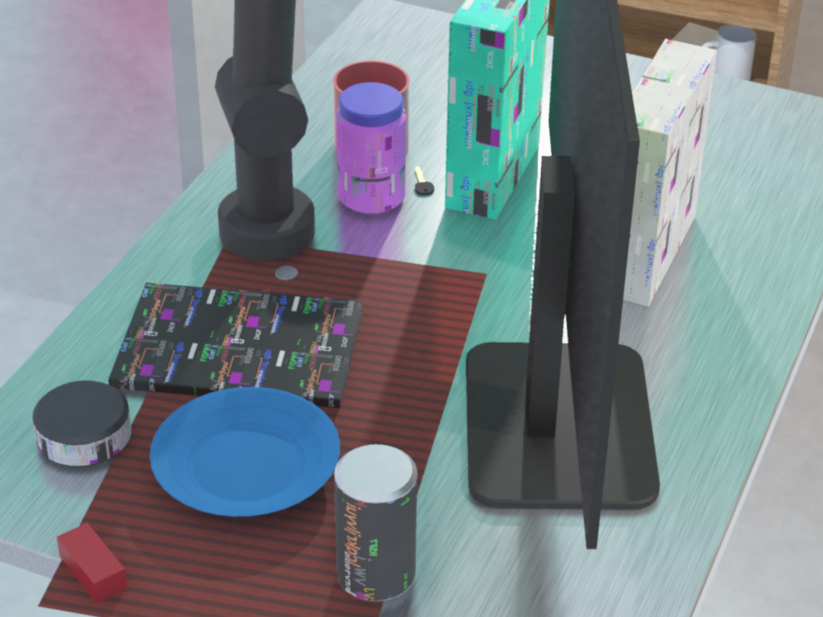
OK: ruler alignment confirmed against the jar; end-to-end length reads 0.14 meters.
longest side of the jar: 0.14 meters
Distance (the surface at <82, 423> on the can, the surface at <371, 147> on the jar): 0.45 meters
